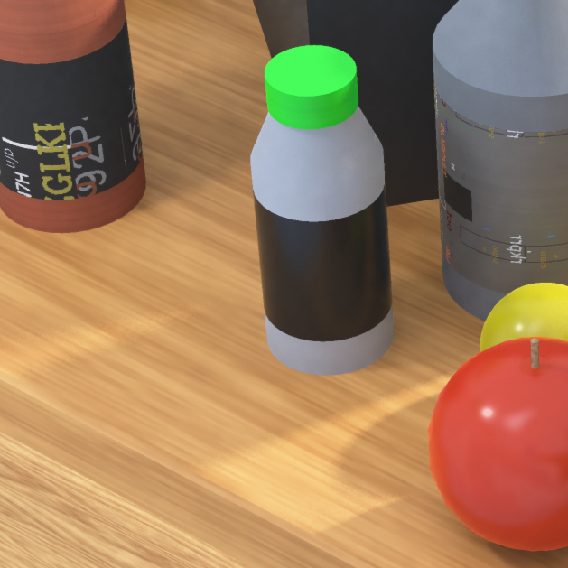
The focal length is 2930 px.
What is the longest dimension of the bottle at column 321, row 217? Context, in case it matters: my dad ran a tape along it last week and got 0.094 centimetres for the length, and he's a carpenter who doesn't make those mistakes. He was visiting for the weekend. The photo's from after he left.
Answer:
Roughly 11.6 centimetres. The 0.094 centimetres figure must have the wrong number or unit.
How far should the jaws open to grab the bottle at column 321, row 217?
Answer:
About 4.4 centimetres
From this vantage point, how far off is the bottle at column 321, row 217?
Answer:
About 96.8 centimetres
